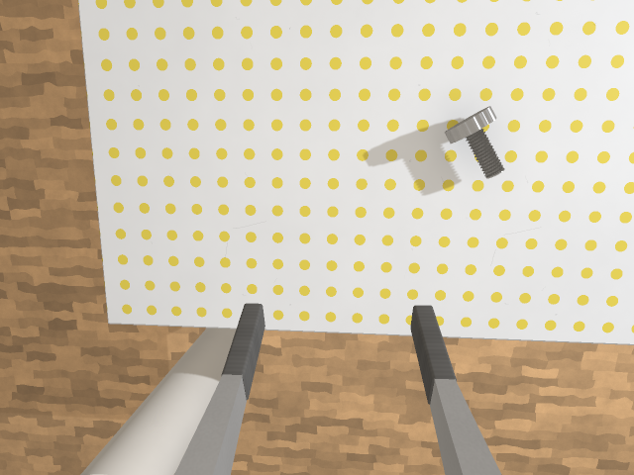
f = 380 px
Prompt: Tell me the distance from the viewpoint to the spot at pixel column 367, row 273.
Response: 35.4 cm.

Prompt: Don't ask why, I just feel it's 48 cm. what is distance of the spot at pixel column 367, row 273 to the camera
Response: 35.4 cm.

